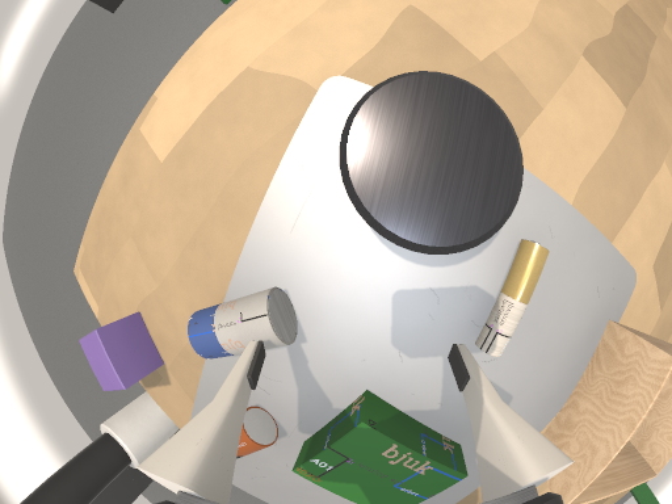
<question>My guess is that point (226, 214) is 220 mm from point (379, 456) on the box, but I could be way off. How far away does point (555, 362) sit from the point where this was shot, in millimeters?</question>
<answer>~130 mm</answer>
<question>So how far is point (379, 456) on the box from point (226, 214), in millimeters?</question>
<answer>~177 mm</answer>
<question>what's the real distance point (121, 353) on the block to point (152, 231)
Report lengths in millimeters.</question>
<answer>~102 mm</answer>
